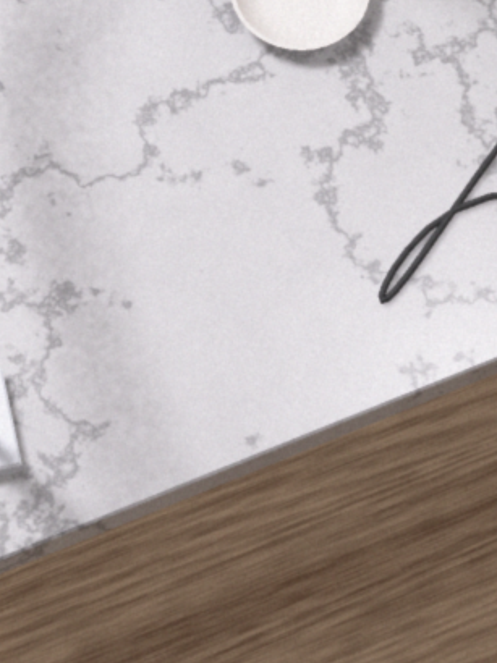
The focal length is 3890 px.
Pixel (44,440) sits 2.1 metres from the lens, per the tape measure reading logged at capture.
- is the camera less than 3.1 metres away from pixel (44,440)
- Yes.
